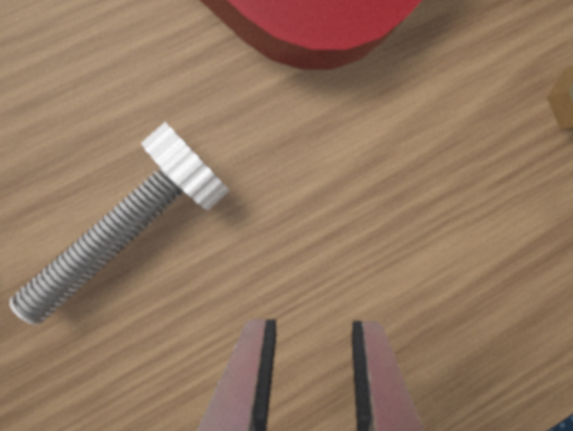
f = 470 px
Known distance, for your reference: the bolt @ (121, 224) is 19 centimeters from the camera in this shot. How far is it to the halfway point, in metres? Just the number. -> 0.095
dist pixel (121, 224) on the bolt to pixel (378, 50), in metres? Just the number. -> 0.14
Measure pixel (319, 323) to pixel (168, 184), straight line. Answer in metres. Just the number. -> 0.096
